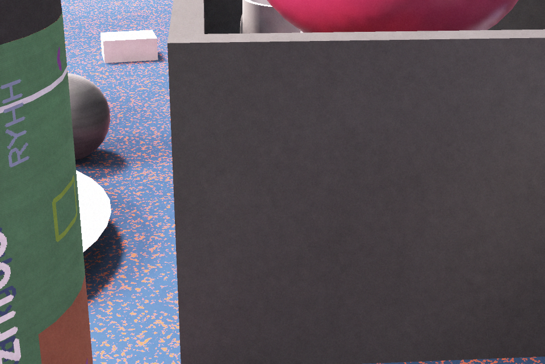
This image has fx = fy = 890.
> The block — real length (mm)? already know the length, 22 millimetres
It's 22 millimetres, as stated.
